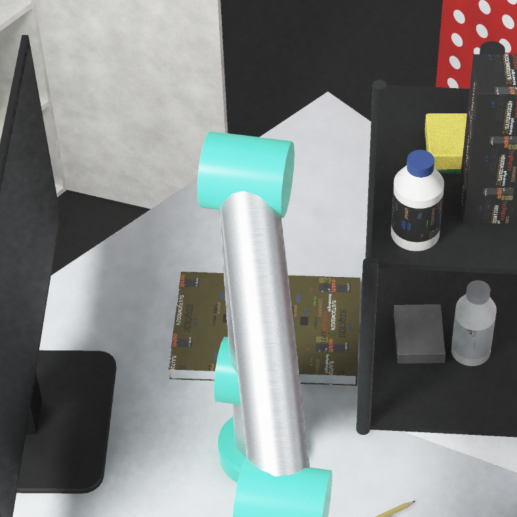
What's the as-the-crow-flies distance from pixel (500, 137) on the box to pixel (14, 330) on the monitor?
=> About 0.59 metres
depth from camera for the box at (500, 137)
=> About 1.69 metres
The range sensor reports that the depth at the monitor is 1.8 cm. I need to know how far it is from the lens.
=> It looks closer to 1.78 metres, so I'd double-check that 1.8 cm.
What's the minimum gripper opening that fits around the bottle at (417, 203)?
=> About 0.05 metres
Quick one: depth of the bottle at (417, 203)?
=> About 1.71 metres
